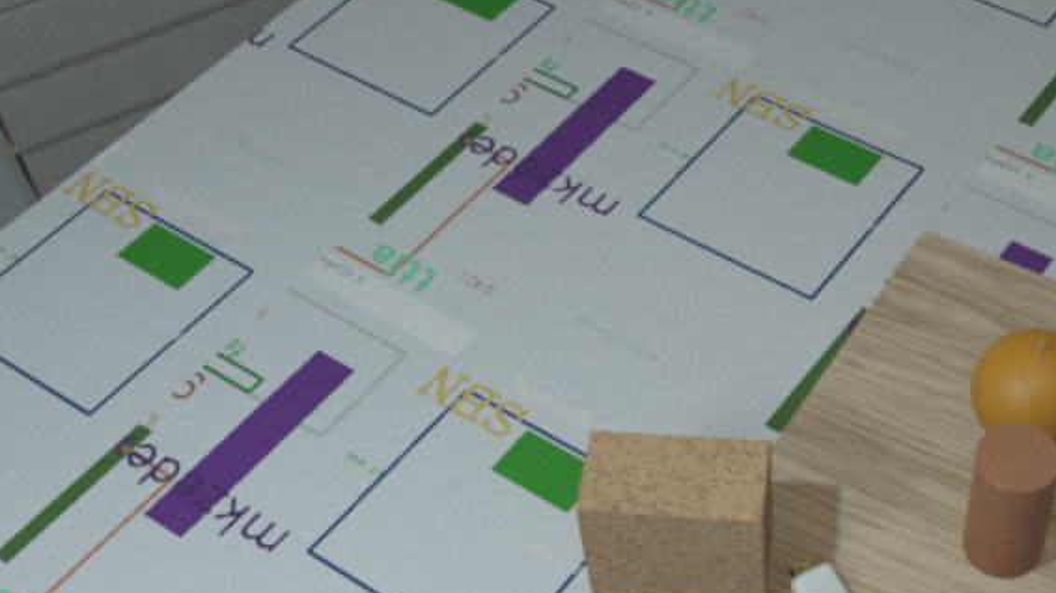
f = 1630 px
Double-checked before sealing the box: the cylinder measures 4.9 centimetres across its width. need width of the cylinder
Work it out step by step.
Physical size = 4.9 cm (from the question)
Answer: 4.9 cm
